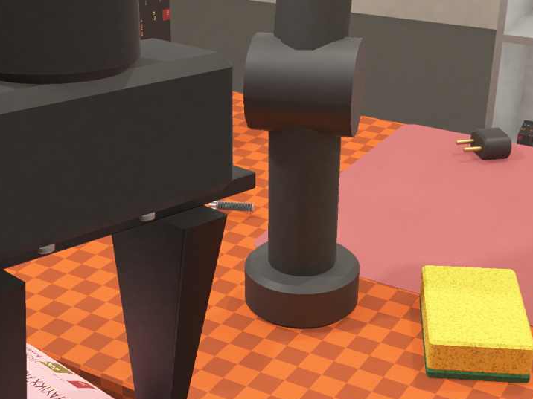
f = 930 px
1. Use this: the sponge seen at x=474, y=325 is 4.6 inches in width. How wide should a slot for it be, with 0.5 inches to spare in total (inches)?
5.1 inches
